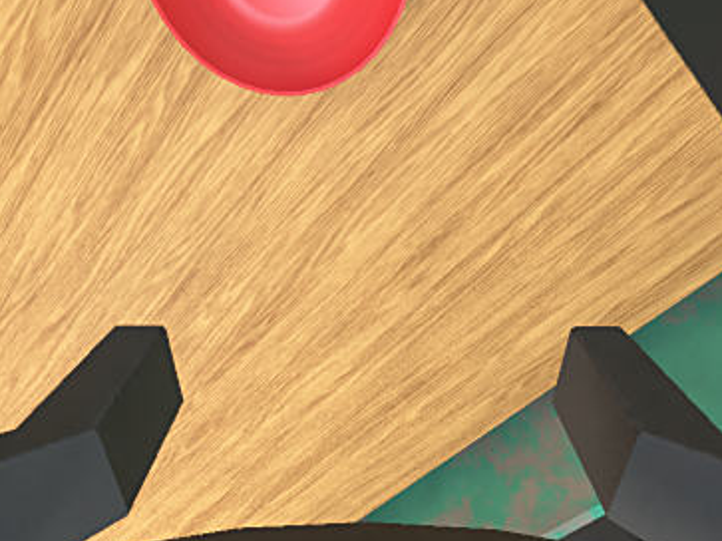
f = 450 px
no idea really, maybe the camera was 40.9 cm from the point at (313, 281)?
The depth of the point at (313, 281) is 42.7 cm.
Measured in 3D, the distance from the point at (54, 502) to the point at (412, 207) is 34.9 cm.
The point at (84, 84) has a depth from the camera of 32.4 cm.
